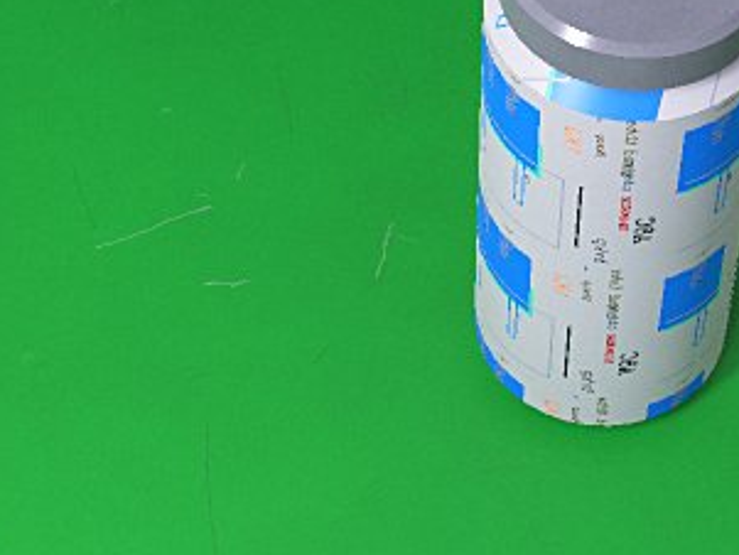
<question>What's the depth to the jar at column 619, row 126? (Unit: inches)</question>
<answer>21.9</answer>
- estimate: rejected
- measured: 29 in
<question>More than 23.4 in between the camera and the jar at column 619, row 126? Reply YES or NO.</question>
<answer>YES.</answer>
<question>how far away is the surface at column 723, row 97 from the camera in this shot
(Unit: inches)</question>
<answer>29</answer>
